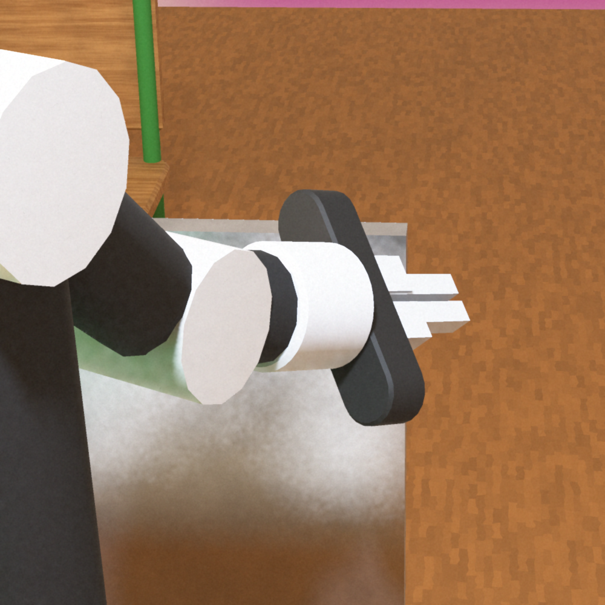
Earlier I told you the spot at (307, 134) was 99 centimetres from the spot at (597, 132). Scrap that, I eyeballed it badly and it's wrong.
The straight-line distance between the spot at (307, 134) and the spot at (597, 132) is 70.7 centimetres.
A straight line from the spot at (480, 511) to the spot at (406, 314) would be 157 centimetres long.
